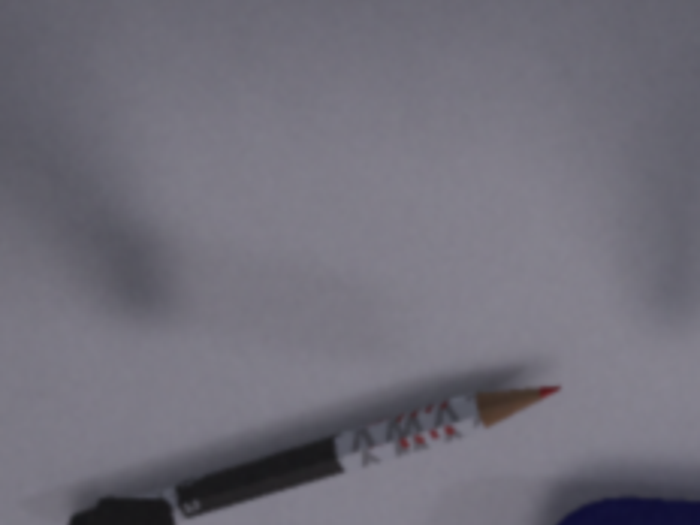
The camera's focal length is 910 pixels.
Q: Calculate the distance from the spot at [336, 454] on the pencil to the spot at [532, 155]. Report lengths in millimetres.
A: Taking depth into account, the spot at [336, 454] on the pencil and the spot at [532, 155] are 61mm apart.
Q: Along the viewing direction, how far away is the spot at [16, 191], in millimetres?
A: In camera coordinates, the spot at [16, 191] has a depth of 140mm.
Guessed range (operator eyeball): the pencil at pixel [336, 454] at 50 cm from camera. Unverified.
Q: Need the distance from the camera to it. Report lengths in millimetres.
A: The distance from the camera to the pencil at pixel [336, 454] is 155mm.
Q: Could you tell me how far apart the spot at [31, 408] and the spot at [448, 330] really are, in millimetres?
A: Measured point to point, the spot at [31, 408] and the spot at [448, 330] are 73mm apart.
